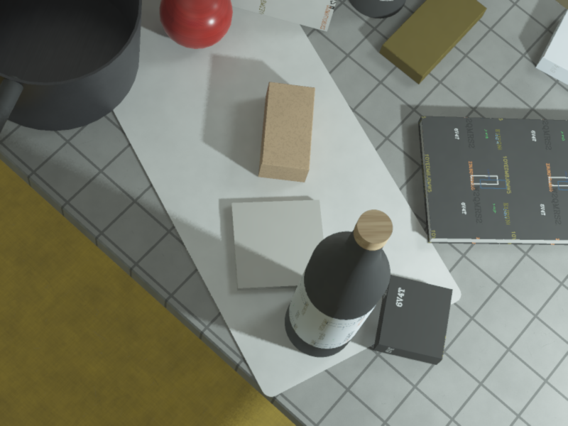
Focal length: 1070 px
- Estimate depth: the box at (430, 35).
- 1288 millimeters
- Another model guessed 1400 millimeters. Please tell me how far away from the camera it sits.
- 1288 millimeters
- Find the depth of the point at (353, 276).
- 943 millimeters
